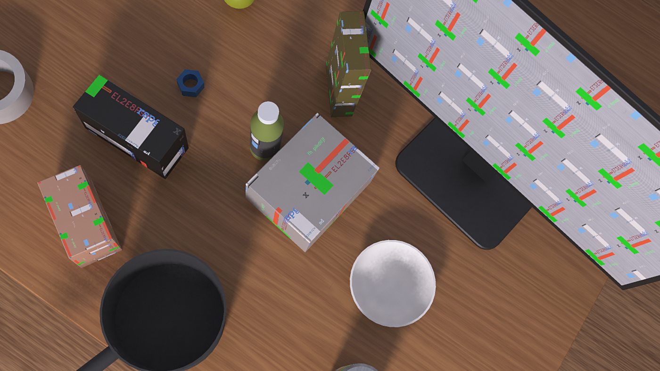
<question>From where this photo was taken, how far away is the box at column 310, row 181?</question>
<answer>105.3 cm.</answer>
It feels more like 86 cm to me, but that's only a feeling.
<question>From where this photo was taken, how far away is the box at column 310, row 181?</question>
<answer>105.3 cm.</answer>
